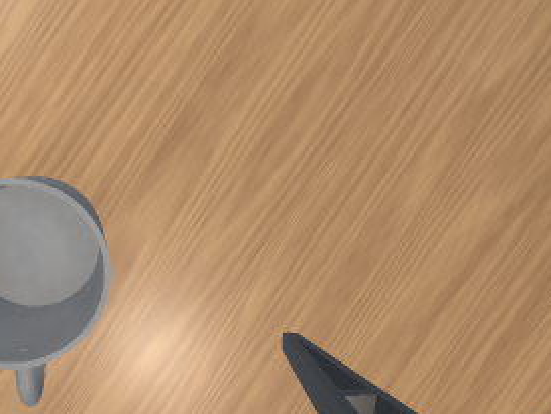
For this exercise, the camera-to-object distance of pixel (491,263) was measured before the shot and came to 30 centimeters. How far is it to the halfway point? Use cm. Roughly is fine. It works out to 15 centimeters.
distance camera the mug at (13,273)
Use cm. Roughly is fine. The depth is 19 centimeters.
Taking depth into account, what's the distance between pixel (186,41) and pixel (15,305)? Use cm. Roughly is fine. Straight line: 15 centimeters.
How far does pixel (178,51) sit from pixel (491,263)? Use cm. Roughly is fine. It comes to 21 centimeters.
